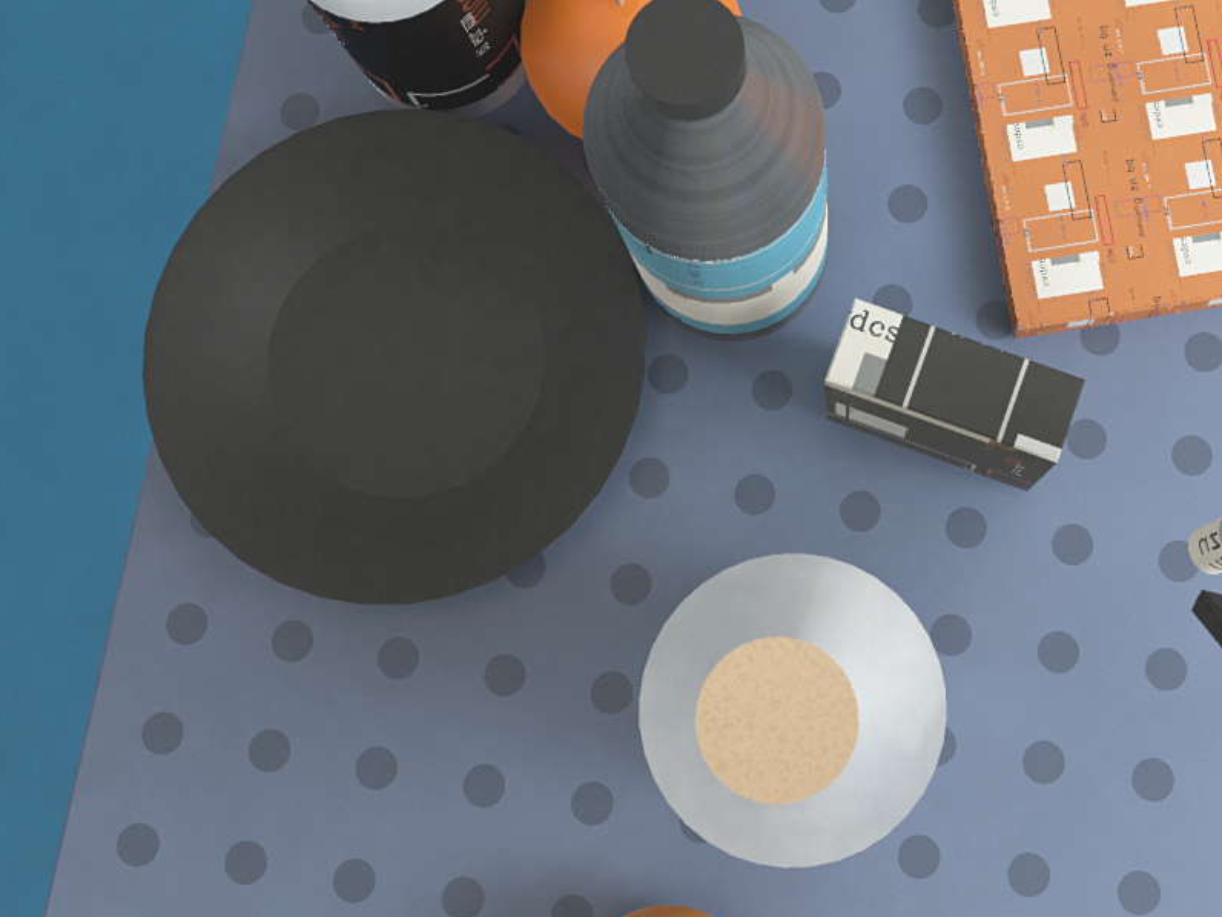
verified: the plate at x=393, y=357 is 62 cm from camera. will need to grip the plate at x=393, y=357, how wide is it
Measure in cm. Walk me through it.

Depth = 62.0 cm (given)
Opposite edges: (143, 357), (645, 357)
Size in pixels = 645 - 143 = 502 px
Focal length ~ 1770 px
True size = depth * size in pixels / focal length = 62.0 * 502 / 1770 = 17.6 cm
